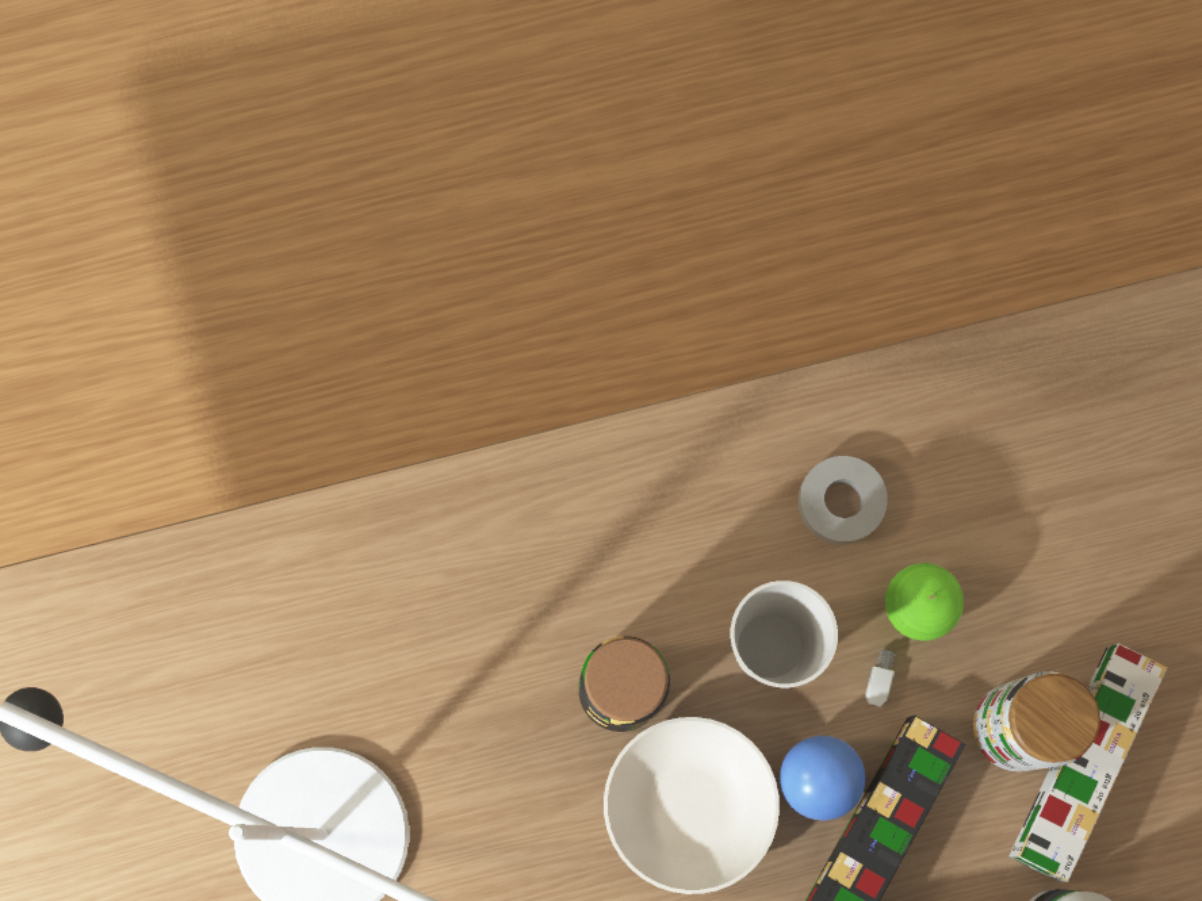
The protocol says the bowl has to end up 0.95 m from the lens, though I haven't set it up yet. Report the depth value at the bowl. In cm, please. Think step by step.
Actual size ~ 13.8 cm
Edges: (604, 805), (778, 805)
Size in pixels = 778 - 604 = 174 px
Focal length ~ 2150 px
Depth = focal length * actual size / size in pixels = 2150 * 13.8 / 174 = 170.5 cm
